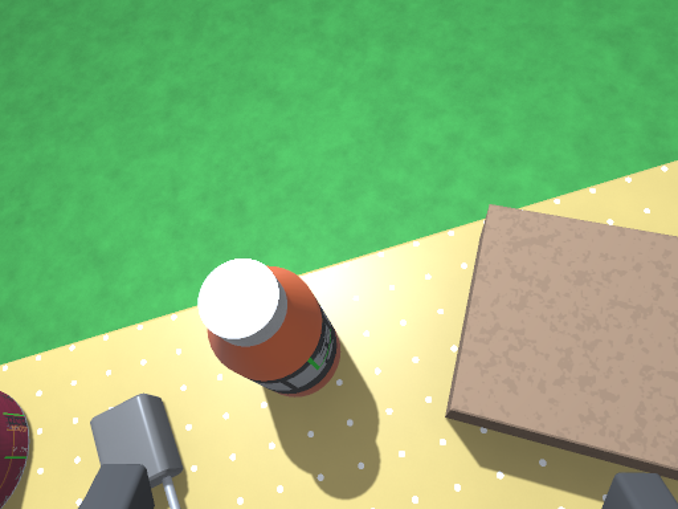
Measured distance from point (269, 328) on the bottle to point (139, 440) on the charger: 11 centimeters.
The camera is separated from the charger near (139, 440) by 23.3 centimeters.
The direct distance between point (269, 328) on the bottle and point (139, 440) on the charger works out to 11 centimeters.
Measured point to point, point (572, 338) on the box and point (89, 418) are 23.9 centimeters apart.
